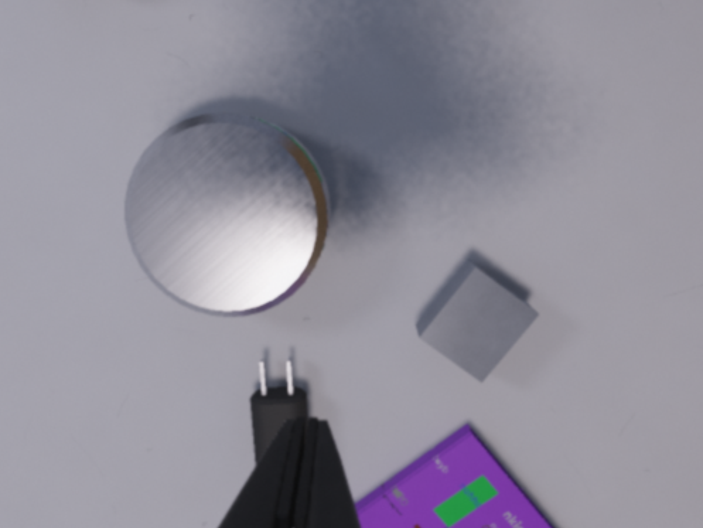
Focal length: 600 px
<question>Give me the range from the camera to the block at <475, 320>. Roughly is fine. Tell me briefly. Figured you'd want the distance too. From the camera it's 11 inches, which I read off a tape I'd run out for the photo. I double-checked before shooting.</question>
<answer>Measured from the camera, the block at <475, 320> is 11 inches away.</answer>
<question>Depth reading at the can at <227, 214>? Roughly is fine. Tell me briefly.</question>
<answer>The camera sees the can at <227, 214> at a depth of 10 inches.</answer>
